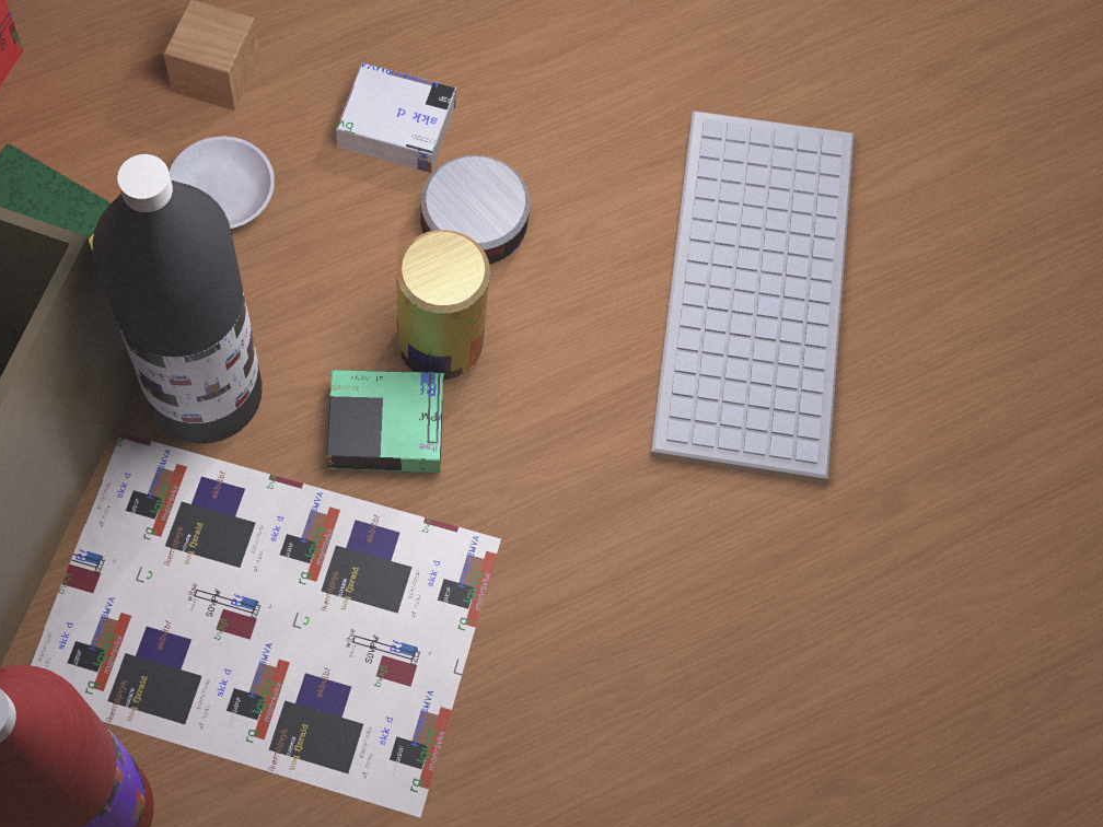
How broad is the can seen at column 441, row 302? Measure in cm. 6.3cm
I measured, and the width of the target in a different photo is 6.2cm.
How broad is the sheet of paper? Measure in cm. 20.8cm
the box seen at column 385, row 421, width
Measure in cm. 8.3cm
